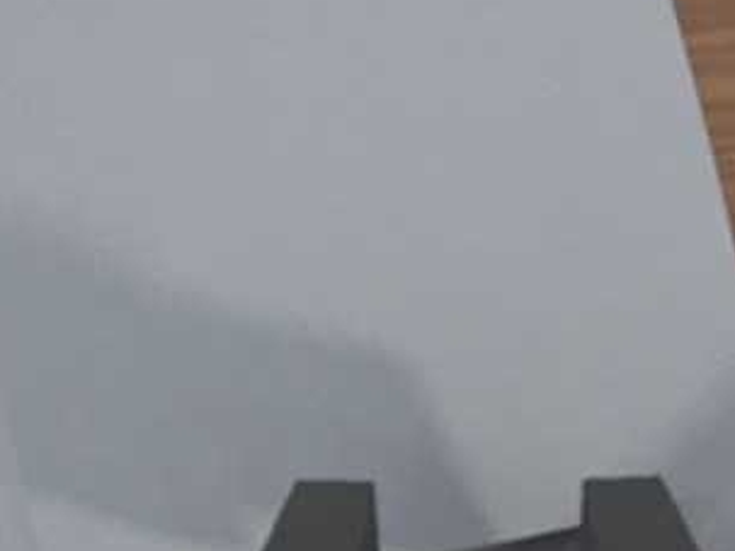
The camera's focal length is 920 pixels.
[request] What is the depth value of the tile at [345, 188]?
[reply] 11.6cm.
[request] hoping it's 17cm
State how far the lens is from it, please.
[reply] 11.6cm.
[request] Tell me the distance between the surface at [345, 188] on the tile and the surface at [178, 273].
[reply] 2.5cm.
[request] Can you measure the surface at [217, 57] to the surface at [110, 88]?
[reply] 1.6cm.
